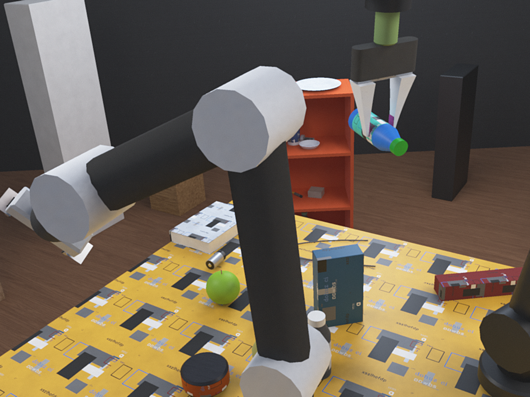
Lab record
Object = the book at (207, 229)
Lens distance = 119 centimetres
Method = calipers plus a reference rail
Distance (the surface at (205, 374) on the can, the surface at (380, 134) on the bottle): 42 centimetres.
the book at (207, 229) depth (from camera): 119 centimetres.
